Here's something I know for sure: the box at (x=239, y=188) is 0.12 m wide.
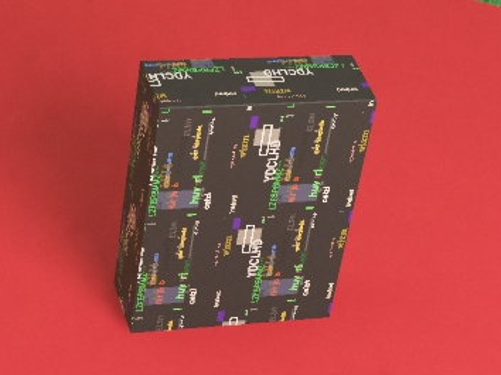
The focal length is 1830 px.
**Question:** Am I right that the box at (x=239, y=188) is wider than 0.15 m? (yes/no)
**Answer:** No

